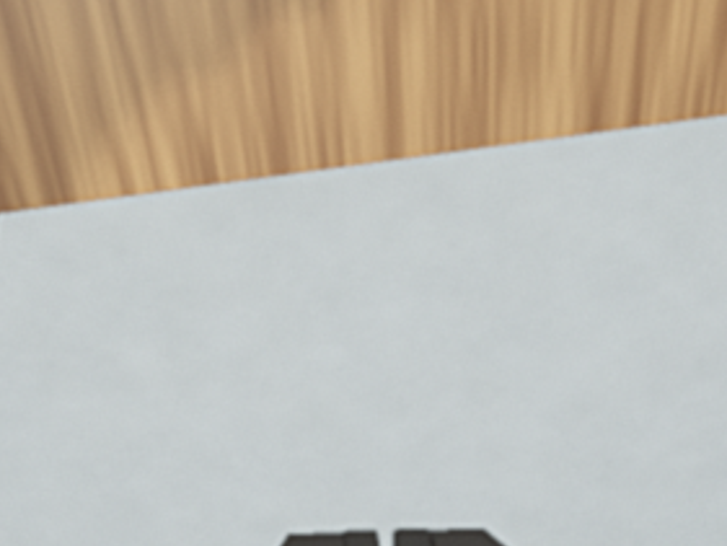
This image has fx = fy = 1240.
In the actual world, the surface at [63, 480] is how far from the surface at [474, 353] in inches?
18.9 inches
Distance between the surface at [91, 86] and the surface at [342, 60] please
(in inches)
3 inches
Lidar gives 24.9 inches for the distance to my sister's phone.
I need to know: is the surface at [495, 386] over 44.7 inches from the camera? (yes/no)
yes
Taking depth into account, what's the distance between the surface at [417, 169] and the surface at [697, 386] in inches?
17.4 inches
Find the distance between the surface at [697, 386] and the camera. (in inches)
55 inches
